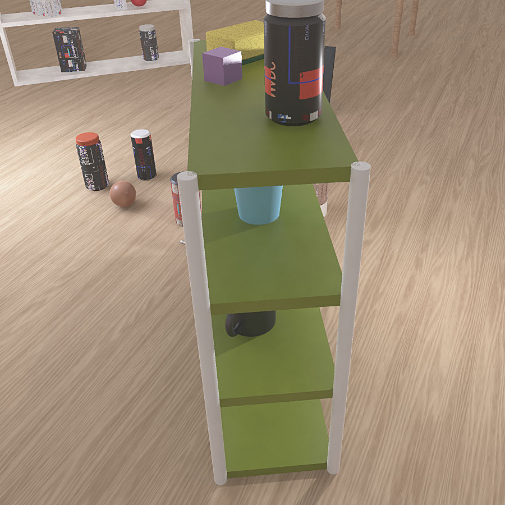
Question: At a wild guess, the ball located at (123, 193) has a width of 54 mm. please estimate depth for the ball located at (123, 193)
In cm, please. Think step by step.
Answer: Real size ≈ 6.5 cm
Edge pixels: (109, 193), (136, 193)
Size in the image = 136 − 109 = 27 px
Focal length ≈ 560 px
Distance = focal length × real size / size in the image = 560 × 6.5 / 27 = 134.8 cm
